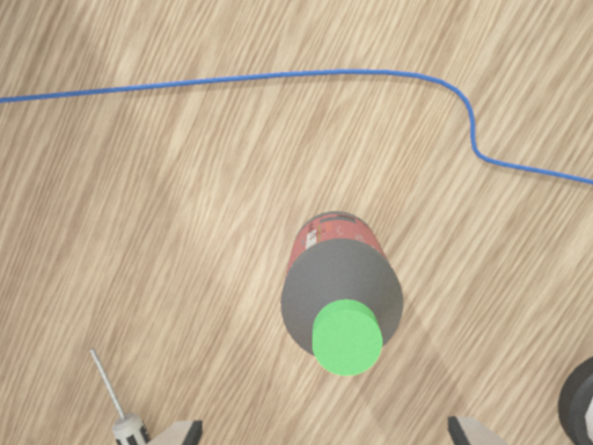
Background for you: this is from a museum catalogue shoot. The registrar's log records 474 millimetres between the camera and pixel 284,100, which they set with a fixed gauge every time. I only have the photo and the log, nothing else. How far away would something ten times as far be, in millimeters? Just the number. 4740
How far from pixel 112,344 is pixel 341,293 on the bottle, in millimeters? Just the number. 315
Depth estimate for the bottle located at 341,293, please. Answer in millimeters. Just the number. 312
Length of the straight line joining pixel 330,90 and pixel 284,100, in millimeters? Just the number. 45
